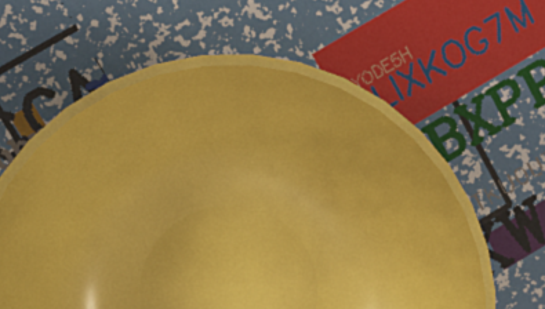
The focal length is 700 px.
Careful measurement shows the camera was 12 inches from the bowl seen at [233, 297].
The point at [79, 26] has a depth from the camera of 12 inches.
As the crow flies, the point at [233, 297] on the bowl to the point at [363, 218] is 3 inches.
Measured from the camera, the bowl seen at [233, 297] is 12 inches away.
